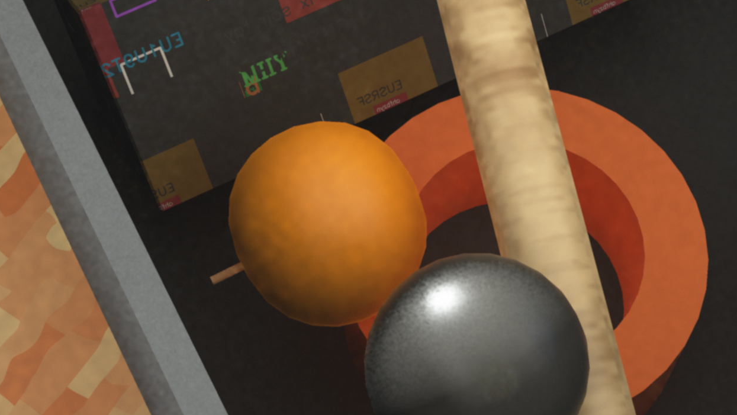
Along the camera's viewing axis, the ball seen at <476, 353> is 41.3 centimeters out.
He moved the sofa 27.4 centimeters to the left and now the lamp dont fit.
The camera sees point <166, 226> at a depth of 60.3 centimeters.
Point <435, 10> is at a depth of 56.4 centimeters.
